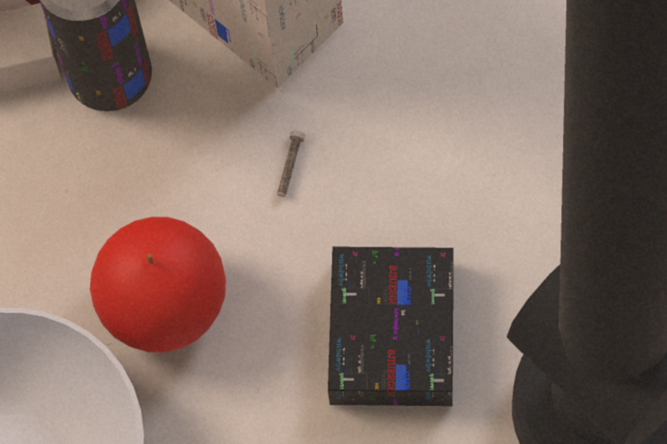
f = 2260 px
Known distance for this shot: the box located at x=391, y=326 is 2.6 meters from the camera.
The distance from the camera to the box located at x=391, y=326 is 2.6 meters.
